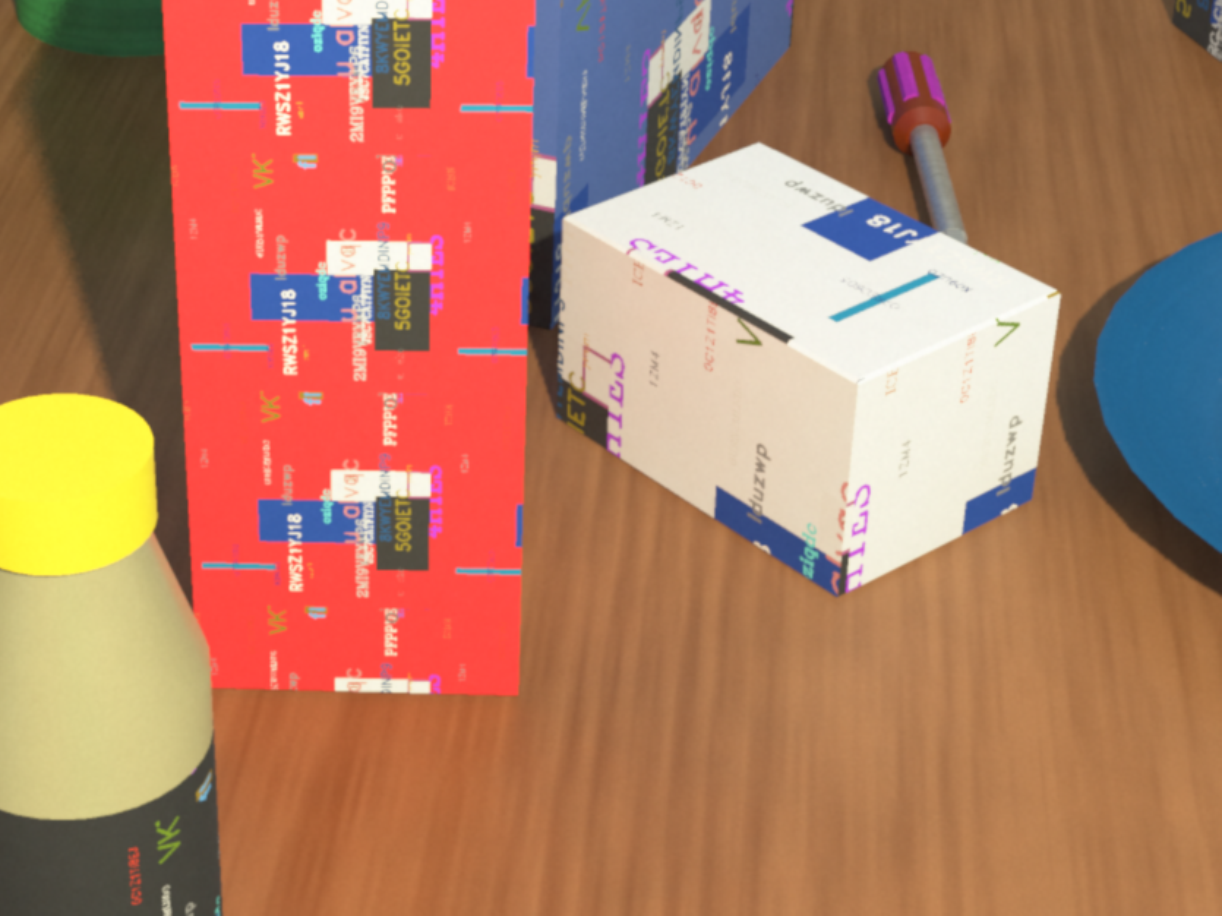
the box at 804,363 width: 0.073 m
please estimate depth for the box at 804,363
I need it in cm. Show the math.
Actual size ≈ 7.3 cm (given)
Endpoints: (717, 518), (876, 202)
Size in the image = √((876 − 717)² + (518 − 202)²) = 354 px
Focal length ≈ 2780 px
Distance = focal length × actual size / size in the image = 2780 × 7.3 / 354 = 57.3 cm
